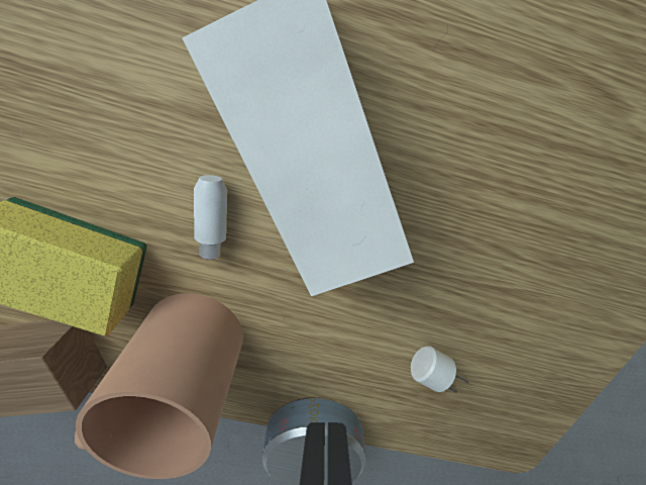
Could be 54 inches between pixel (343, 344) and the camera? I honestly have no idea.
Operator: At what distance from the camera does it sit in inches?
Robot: about 11.1 inches
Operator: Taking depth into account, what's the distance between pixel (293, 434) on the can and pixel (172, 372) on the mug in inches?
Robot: about 4.9 inches
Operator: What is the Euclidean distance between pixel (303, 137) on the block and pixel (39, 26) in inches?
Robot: about 6.2 inches
